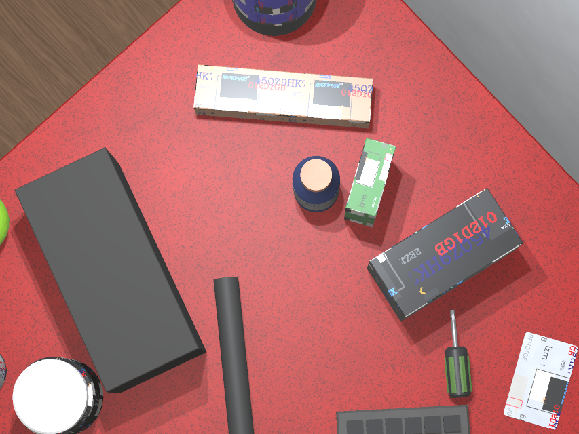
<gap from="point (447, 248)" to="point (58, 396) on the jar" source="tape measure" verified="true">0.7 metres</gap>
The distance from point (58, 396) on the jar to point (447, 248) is 0.7 metres.
